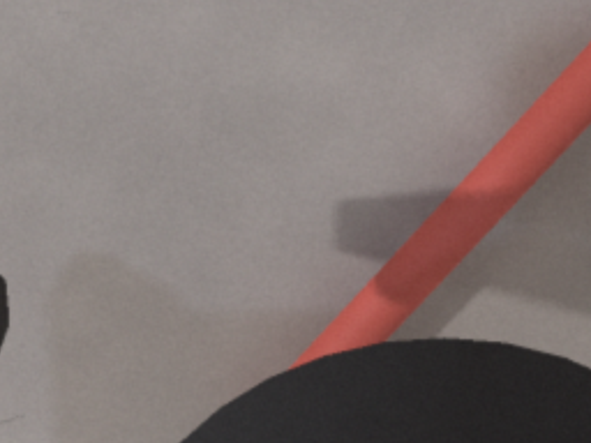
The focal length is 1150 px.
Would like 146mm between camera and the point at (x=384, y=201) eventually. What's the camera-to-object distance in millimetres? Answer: 189
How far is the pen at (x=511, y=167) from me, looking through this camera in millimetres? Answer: 178
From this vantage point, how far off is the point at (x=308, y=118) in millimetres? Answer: 183
